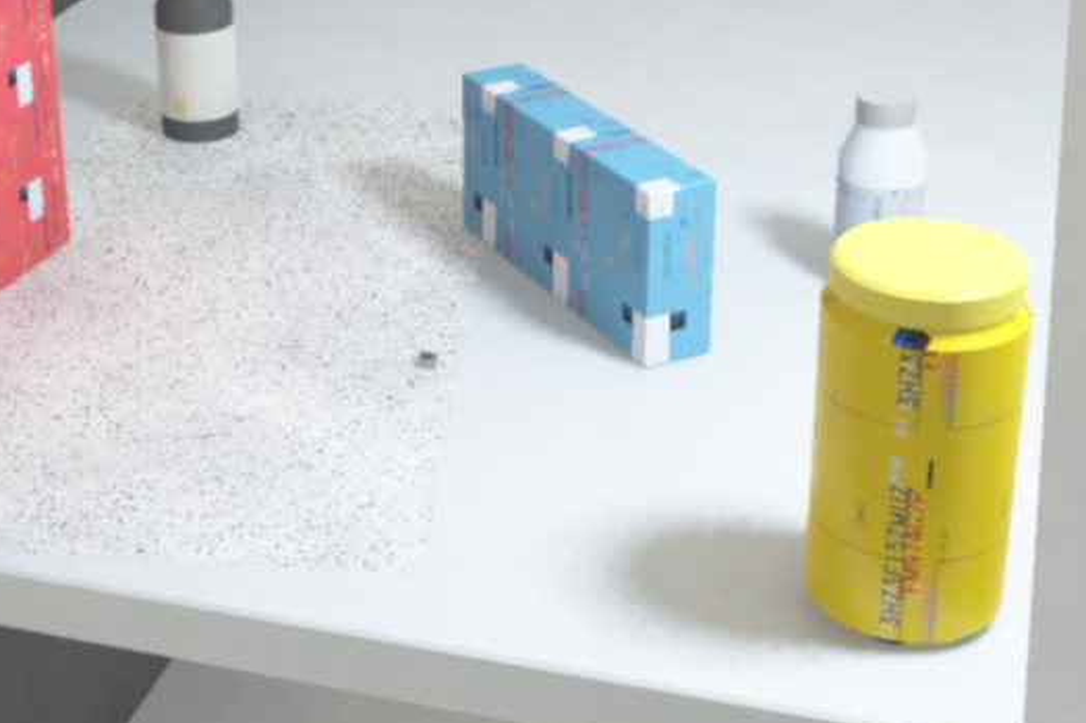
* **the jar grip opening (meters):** 0.073
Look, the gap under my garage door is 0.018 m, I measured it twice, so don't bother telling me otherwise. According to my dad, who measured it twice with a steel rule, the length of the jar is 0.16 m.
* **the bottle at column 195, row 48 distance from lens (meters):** 1.271
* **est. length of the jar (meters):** 0.16
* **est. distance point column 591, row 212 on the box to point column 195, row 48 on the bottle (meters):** 0.342
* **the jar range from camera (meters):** 0.746
